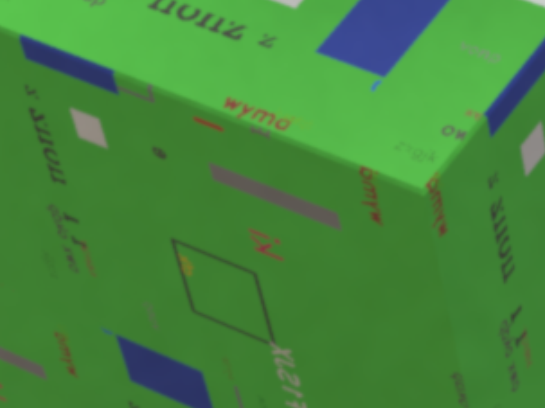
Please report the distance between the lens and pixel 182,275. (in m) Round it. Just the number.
0.73
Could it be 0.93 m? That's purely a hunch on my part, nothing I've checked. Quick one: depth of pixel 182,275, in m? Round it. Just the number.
0.73
